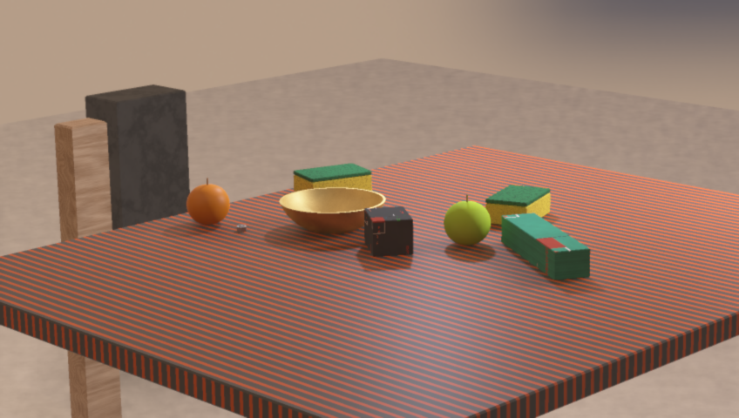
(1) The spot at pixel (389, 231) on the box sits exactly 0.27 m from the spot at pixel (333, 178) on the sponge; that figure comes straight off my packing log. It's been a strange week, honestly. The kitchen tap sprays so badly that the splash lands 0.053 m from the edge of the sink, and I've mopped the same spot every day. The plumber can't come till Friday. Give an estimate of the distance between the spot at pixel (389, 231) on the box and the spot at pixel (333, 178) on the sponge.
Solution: 0.27 m
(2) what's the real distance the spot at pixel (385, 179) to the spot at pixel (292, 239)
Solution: Roughly 0.3 m
